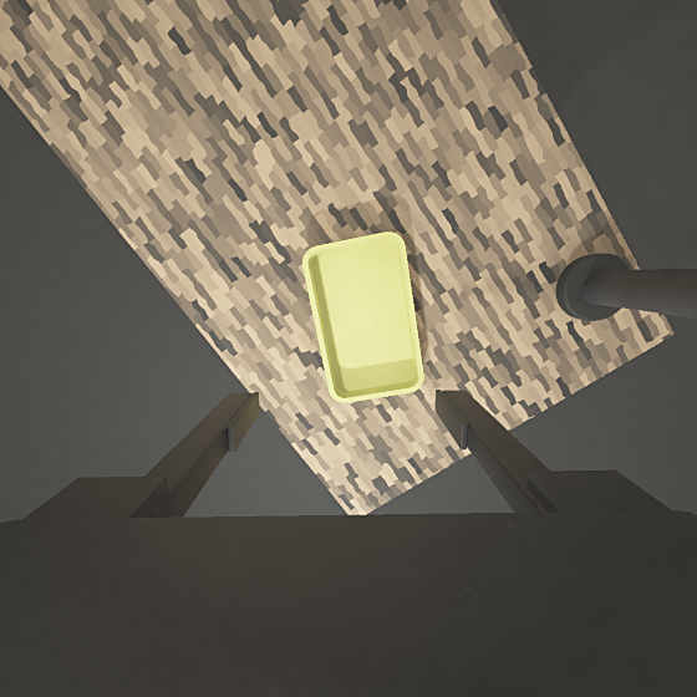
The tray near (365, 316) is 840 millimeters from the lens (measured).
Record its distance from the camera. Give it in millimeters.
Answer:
840
